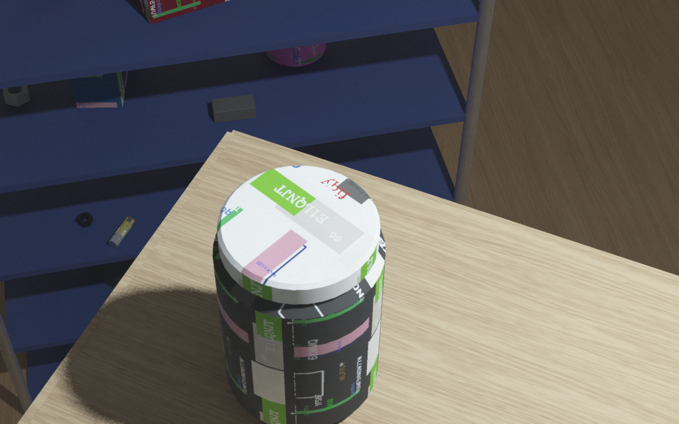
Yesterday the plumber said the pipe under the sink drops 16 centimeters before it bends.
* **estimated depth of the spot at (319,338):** 54 centimeters
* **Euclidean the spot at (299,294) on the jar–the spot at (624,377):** 22 centimeters
